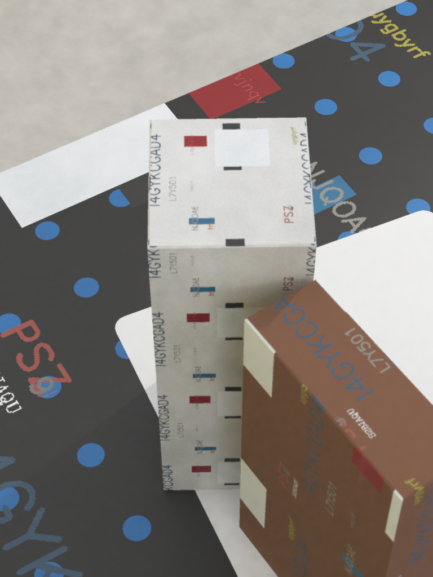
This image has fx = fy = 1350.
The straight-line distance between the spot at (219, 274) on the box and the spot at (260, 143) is 61 mm.
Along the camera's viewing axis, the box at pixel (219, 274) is 554 mm out.
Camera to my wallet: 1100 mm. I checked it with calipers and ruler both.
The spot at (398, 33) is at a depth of 909 mm.
